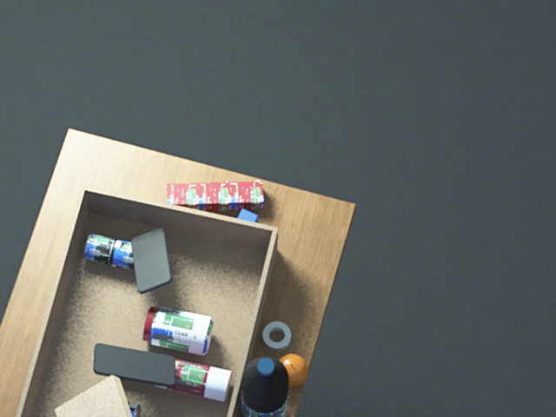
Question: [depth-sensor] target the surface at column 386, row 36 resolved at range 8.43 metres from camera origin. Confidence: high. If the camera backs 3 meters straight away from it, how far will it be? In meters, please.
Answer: 11.43 meters.

